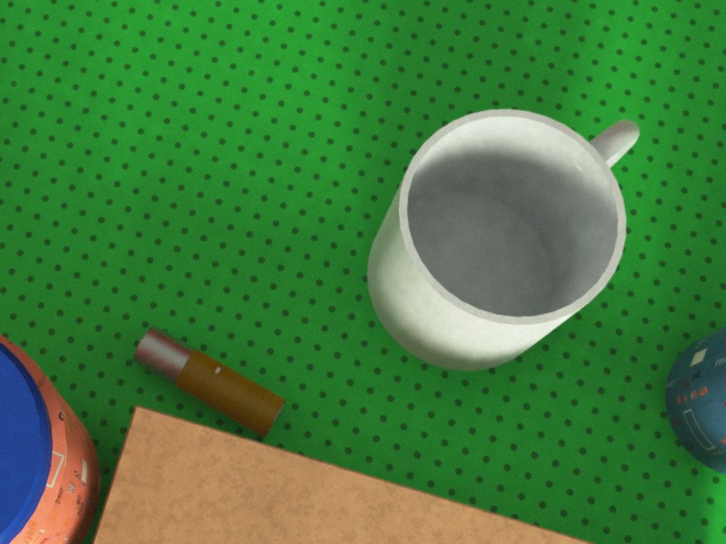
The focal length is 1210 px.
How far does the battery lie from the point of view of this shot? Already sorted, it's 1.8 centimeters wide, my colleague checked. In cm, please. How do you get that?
Physical size = 1.8 cm (given)
Endpoints: (197, 398), (218, 361)
Apparent size = sqrt((218 - 197)^2 + (398 - 361)^2) = 43 px
Distance from the camera = focal length * physical size / apparent size = 1210 * 1.8 / 43 = 50.7 cm
